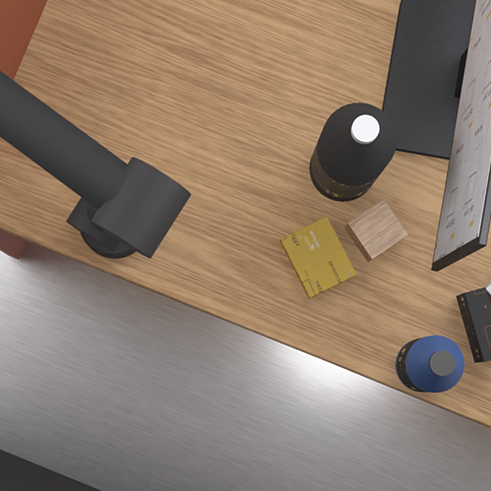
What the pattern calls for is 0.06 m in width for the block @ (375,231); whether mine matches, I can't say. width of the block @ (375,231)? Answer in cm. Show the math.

Depth ≈ 193.2 cm
Edges: (355, 244), (395, 217)
Size in pixels = √((395 − 355)² + (244 − 217)²) = 48 px
Focal length ≈ 1510 px
Real size = depth × size in pixels / focal length = 193.2 × 48 / 1510 = 6.1 cm
